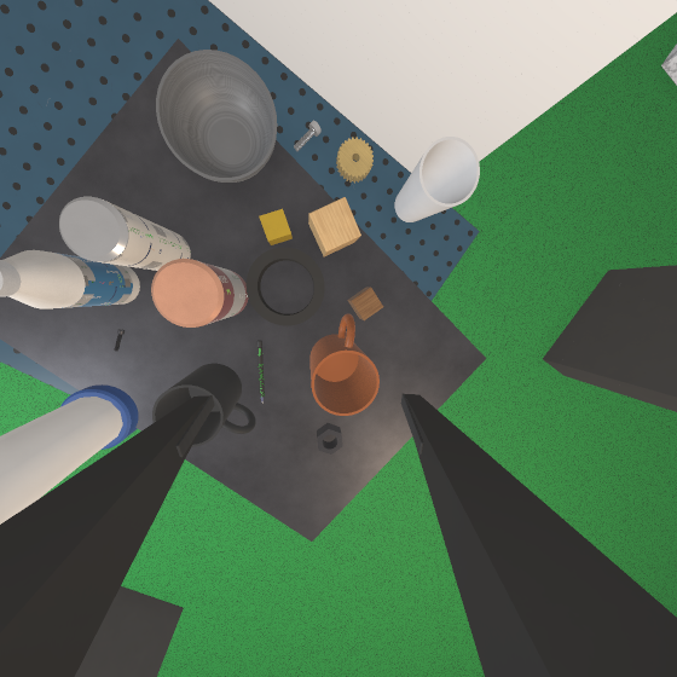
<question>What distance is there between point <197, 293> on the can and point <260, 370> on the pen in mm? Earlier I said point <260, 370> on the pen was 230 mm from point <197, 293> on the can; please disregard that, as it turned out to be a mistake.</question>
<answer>165 mm</answer>
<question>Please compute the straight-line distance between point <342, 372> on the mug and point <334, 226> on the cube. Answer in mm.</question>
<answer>210 mm</answer>
